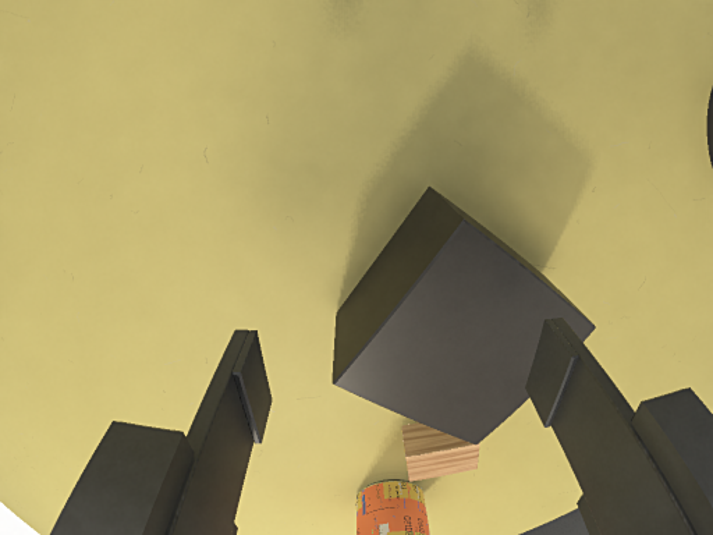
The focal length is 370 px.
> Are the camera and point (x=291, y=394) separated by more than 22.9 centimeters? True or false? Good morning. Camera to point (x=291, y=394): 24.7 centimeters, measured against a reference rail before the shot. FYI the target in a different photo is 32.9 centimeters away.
true
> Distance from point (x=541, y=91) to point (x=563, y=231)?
approx. 8.6 centimeters
